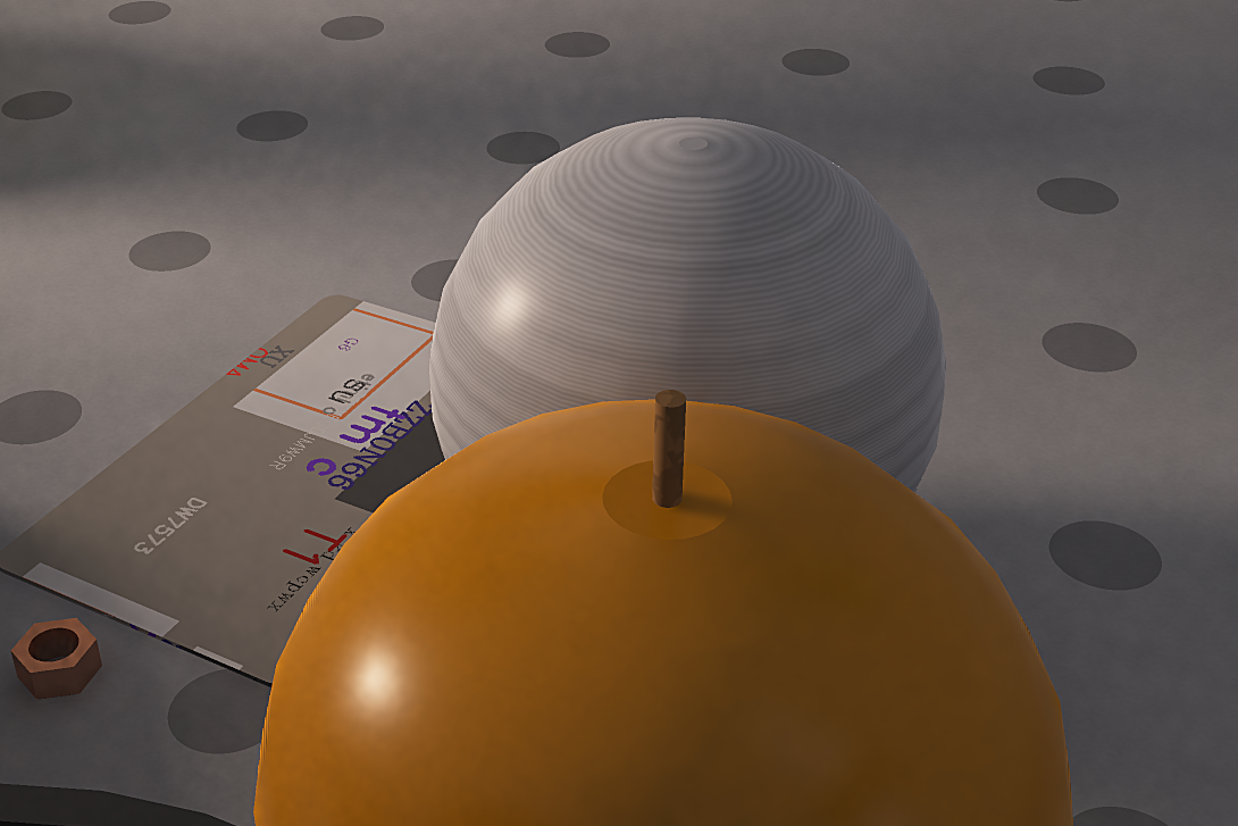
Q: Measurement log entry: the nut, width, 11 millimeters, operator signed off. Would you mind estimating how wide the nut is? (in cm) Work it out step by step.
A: True size ≈ 1.1 cm (given)
Answer: 1.1 cm
